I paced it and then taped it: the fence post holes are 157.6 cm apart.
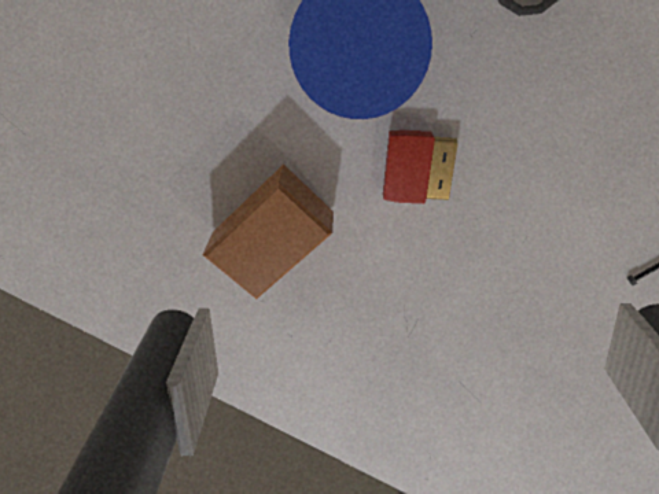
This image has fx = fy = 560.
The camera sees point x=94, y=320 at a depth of 27.8 cm.
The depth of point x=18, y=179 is 24.4 cm.
